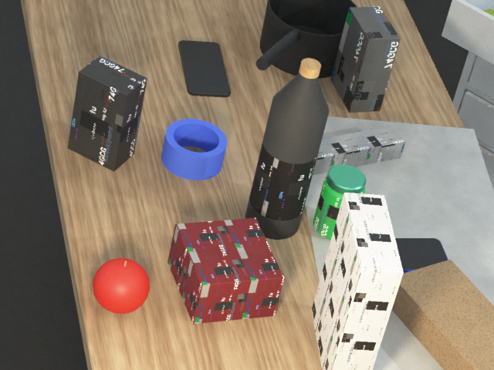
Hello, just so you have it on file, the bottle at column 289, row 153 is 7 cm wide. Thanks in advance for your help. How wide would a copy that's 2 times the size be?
14 cm
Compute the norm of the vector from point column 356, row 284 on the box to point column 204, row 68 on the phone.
about 64 cm
